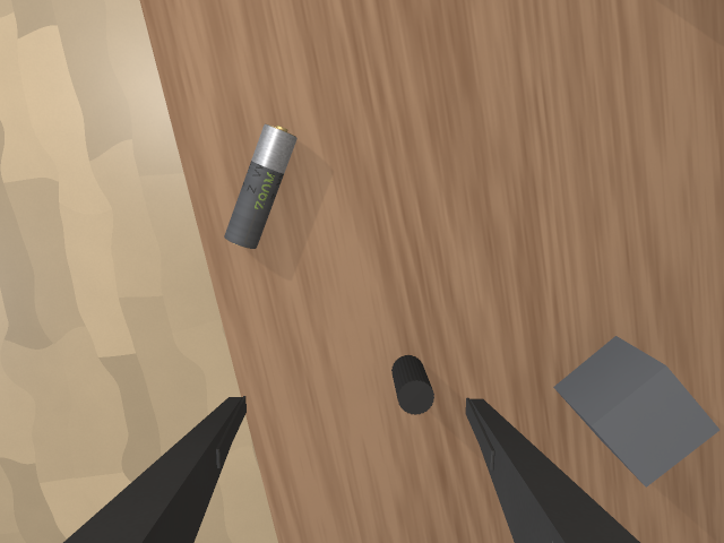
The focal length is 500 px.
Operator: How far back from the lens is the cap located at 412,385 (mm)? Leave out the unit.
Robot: 201
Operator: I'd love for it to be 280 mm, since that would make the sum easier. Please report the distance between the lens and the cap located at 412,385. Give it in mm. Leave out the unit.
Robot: 201
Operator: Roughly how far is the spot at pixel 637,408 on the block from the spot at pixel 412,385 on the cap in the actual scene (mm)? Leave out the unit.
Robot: 90
